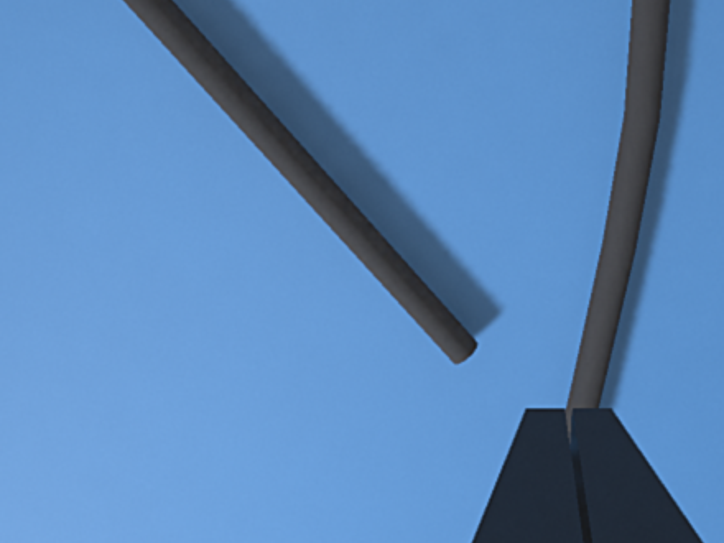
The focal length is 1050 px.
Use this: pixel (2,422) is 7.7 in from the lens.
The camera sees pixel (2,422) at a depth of 7.7 in.
